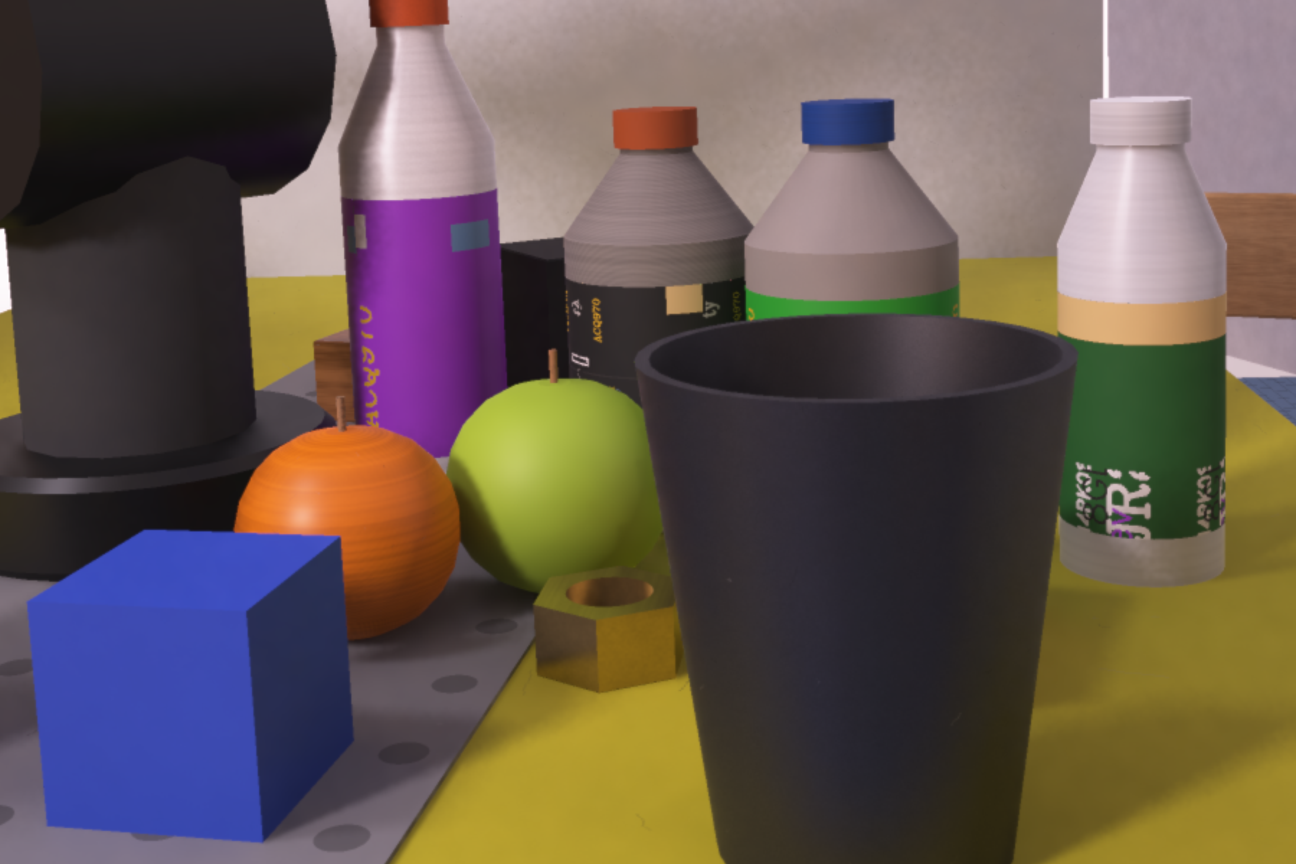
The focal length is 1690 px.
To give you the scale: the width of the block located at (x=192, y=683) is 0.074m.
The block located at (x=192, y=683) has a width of 0.074m.
